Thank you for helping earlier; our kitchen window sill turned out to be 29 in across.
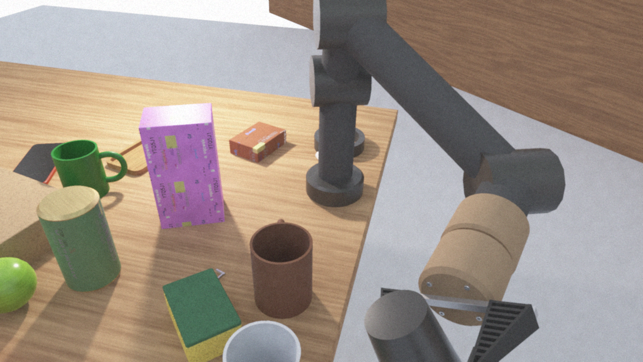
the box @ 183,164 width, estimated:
3.7 in
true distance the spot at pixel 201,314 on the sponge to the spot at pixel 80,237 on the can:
6.7 in
